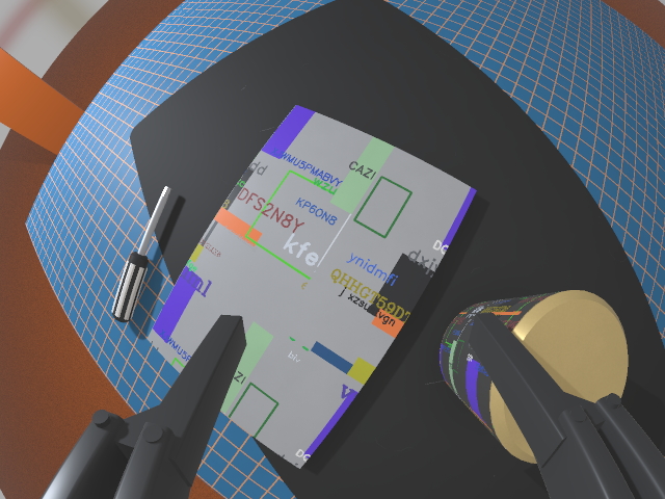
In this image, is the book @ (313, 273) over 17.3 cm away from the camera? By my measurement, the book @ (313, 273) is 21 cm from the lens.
Yes
